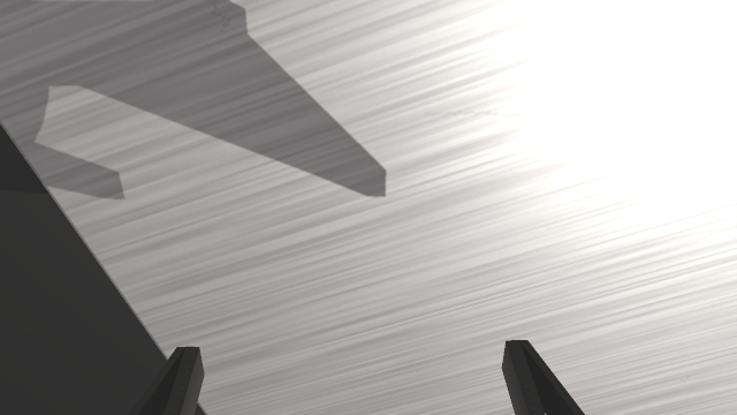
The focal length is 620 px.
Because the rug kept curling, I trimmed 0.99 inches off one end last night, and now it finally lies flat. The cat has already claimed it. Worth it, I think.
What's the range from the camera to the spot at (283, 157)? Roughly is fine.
approximately 6 inches
